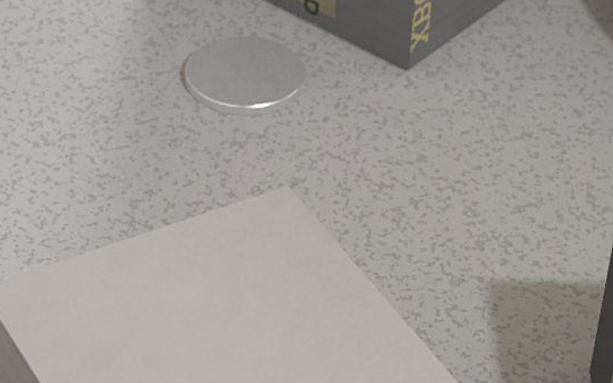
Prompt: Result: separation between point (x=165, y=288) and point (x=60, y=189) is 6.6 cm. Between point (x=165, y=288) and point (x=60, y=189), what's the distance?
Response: 6.6 cm.

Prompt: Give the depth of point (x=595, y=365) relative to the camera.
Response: 22.2 cm.

